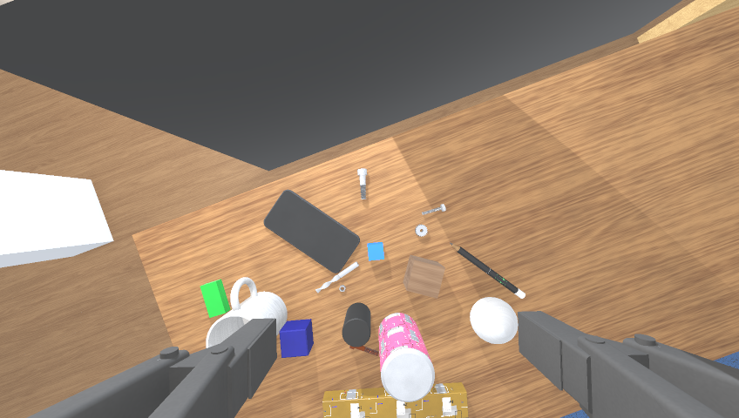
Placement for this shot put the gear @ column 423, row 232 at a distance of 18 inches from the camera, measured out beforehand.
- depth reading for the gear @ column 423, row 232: 18 inches
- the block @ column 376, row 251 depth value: 17 inches
